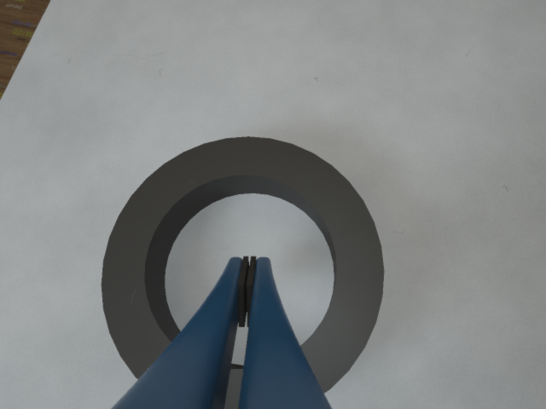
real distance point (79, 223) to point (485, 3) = 23.2 cm
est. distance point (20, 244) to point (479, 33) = 24.9 cm
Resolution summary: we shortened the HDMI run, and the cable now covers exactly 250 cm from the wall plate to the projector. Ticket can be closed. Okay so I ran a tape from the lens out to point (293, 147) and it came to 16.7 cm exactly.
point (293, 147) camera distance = 16.7 cm
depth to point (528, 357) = 15.7 cm
